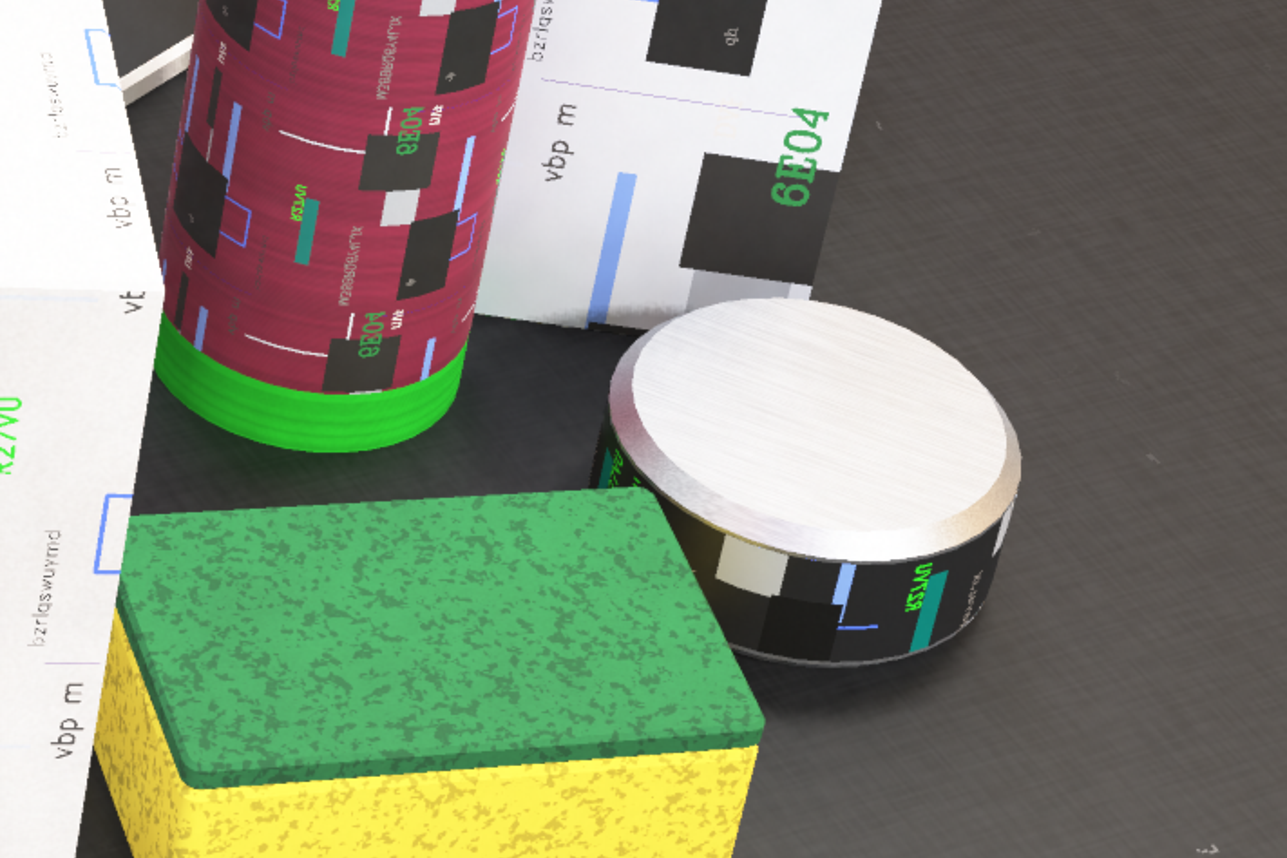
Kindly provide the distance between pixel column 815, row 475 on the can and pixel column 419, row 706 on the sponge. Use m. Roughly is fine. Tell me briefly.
About 0.12 m.
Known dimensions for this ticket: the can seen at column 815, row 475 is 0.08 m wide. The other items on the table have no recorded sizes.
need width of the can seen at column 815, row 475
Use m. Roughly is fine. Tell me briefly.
0.08 m wide.
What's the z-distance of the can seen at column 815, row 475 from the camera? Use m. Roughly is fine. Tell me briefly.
It's 1.07 m away.
